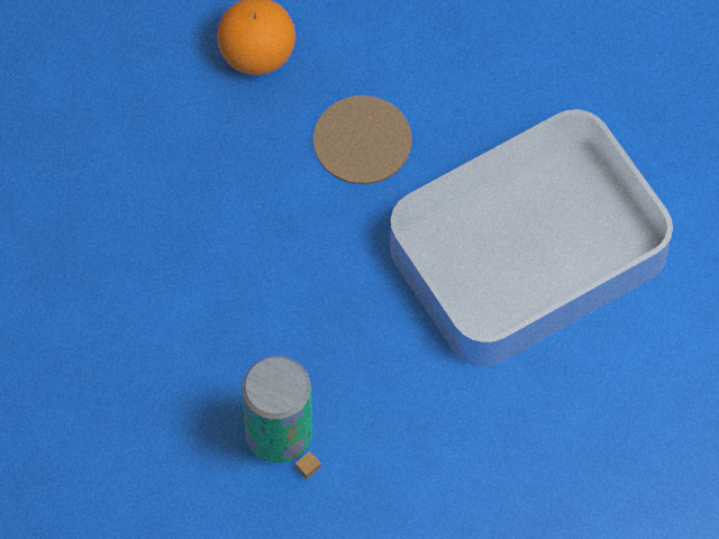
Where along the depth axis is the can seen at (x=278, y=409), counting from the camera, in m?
2.84 m

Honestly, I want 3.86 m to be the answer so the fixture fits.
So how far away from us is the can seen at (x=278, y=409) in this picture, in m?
2.84 m

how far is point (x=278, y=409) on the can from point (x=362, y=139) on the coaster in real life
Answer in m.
0.38 m

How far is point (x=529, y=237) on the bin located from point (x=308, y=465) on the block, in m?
0.34 m

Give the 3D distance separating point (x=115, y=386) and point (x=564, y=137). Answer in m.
0.53 m

